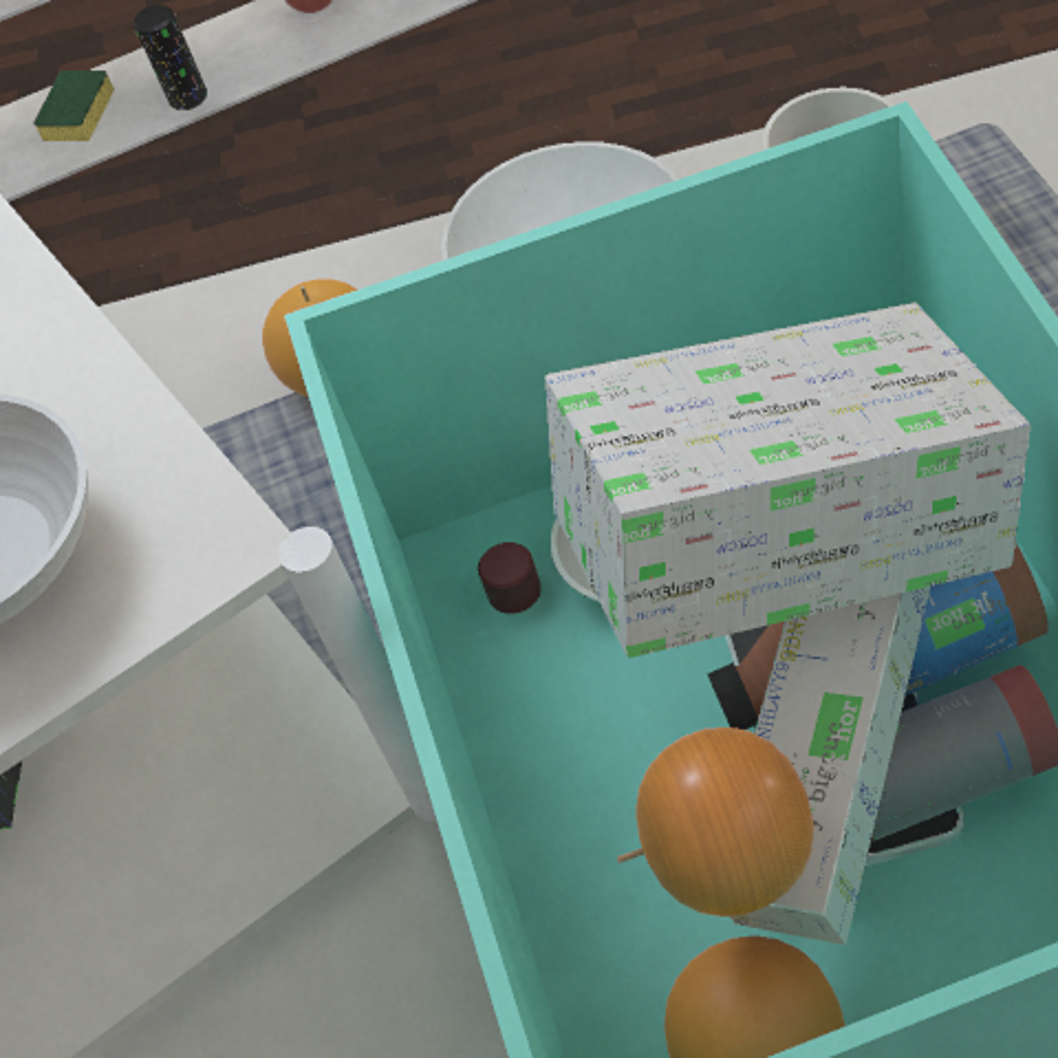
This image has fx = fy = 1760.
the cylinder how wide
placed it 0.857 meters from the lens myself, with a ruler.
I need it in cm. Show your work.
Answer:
Distance from the camera = 85.7 cm (given)
Opposite edges: (482, 586), (535, 569)
Size in the image = sqrt((535 - 482)^2 + (586 - 569)^2) = 56 px
Physical size = distance from the camera * size in the image / focal length = 85.7 * 56 / 1760 = 2.7 cm
